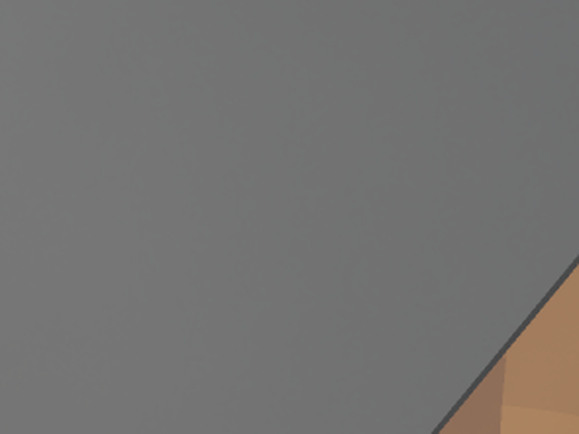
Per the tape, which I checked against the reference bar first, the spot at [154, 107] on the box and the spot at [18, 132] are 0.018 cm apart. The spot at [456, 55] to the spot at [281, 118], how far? Somewhere around 0.019 m.
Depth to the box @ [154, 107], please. 0.078 m, roughly.
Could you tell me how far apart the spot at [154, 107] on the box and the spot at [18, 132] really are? Roughly 0.018 m. The 0.018 cm figure must have the wrong number or unit.
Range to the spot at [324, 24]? Its depth is about 0.075 m.
